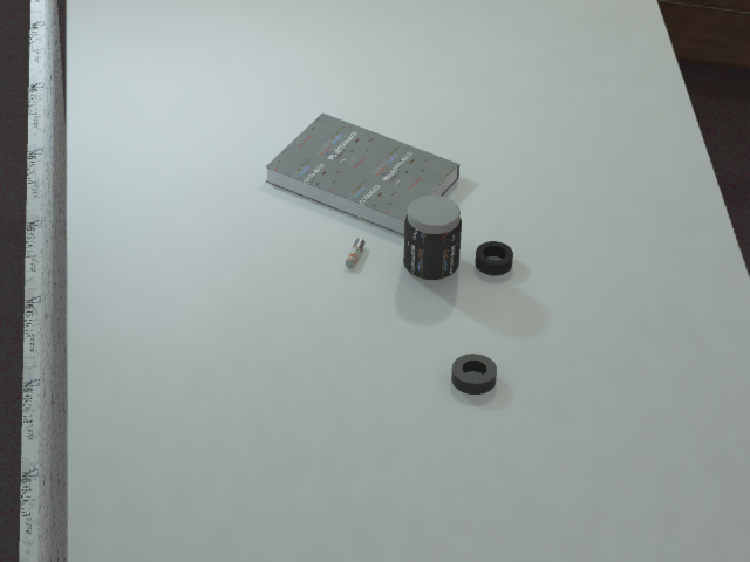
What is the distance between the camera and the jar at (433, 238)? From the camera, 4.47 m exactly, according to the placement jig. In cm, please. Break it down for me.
Depth ≈ 447.0 cm (as stated)
There's nothing to calculate: the depth is 447.0 cm.
